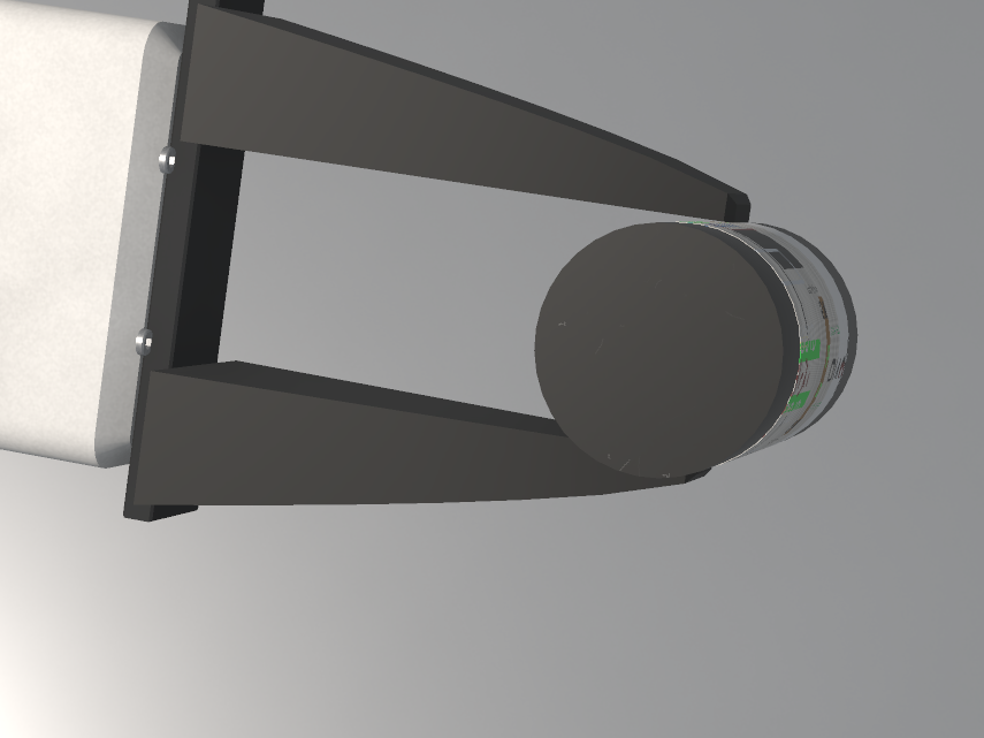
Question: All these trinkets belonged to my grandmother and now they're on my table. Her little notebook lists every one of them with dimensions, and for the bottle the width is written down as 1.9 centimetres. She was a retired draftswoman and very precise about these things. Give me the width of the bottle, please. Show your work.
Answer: True size: about 1.9 cm (as stated)
No estimate is needed, so the answer is 1.9 cm.
